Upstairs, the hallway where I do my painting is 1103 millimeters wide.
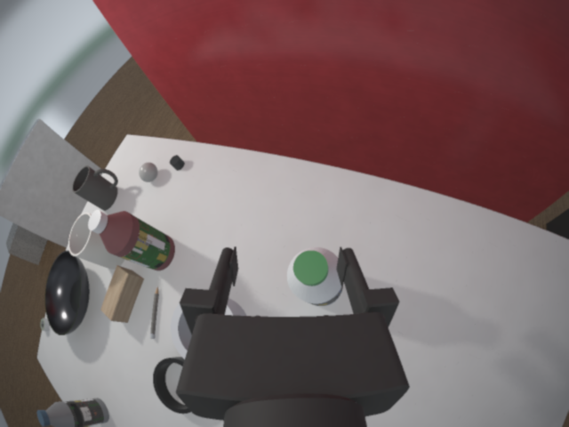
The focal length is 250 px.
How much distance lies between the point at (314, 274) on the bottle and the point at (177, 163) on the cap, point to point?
376 millimeters.
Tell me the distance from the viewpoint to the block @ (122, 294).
341 millimeters.
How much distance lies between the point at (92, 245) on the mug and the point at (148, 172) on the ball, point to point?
185 millimeters.
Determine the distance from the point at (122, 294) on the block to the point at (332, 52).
554 millimeters.
